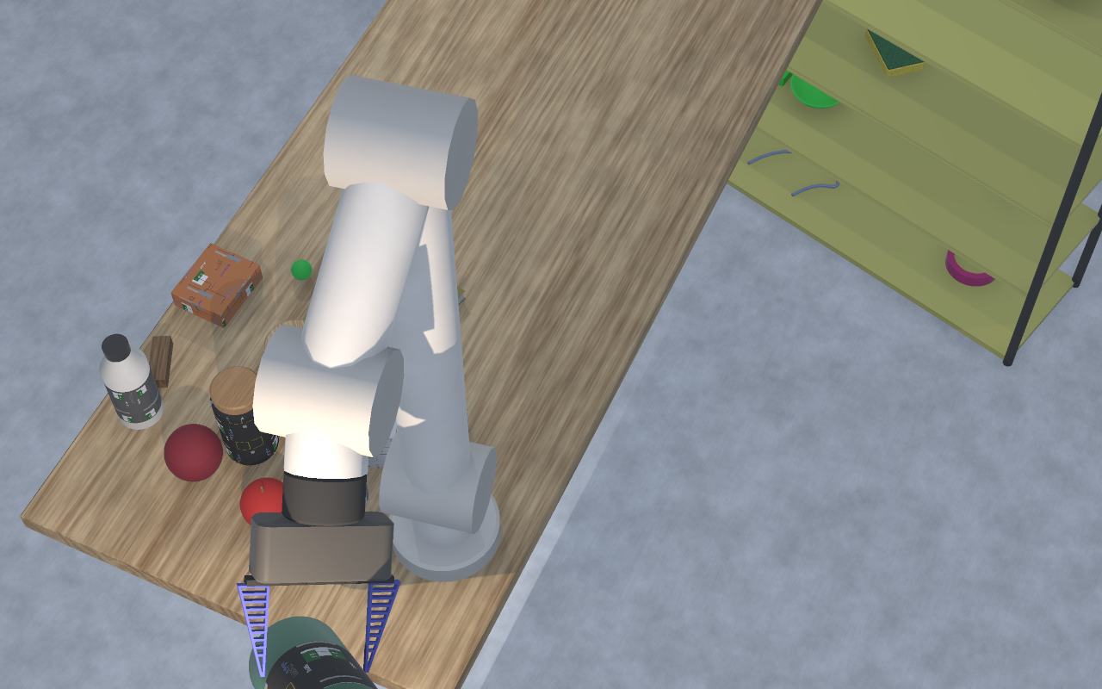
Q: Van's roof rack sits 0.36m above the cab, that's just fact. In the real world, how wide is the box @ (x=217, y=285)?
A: about 0.08m
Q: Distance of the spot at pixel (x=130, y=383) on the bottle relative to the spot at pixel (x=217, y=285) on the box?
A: about 0.21m
